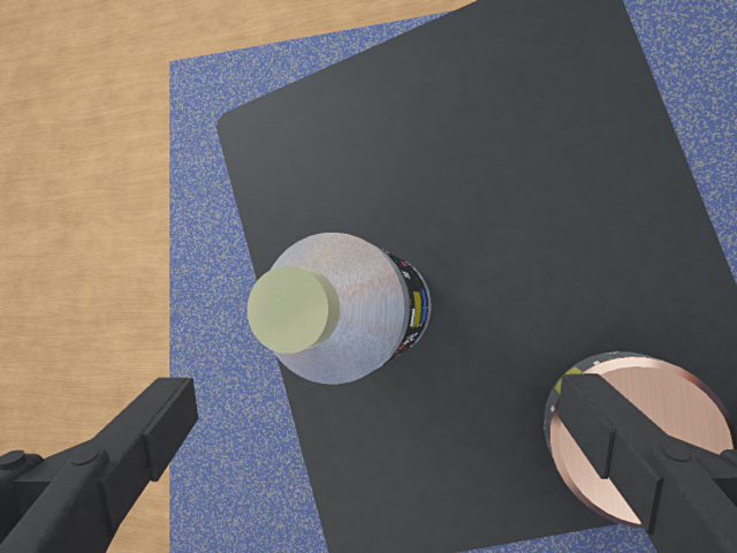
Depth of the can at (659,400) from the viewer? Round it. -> 9 inches.
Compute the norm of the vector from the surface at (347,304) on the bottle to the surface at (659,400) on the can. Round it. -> 7 inches.
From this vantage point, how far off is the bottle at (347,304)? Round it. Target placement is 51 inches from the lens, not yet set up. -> 7 inches.
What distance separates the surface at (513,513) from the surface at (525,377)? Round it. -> 3 inches.
